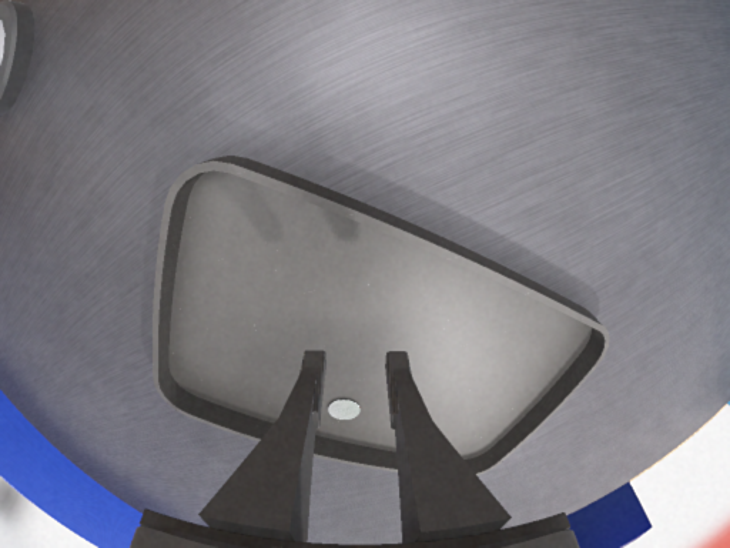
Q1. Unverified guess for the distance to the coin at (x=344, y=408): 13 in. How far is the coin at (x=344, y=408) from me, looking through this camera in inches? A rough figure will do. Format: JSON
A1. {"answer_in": 9}

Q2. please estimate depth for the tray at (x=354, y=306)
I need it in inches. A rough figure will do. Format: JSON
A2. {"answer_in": 7}

